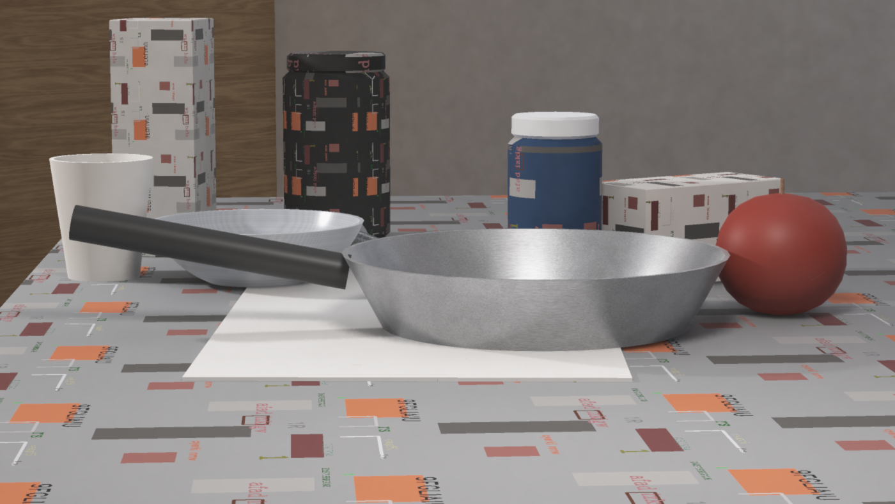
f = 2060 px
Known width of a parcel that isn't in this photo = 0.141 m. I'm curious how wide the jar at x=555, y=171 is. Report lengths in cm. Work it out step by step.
Distance from the camera ≈ 142.2 cm
Opposite edges: (507, 171), (601, 171)
Size in pixels = 601 - 507 = 94 px
Actual size = distance from the camera · size in pixels / focal length = 142.2 · 94 / 2060 = 6.5 cm
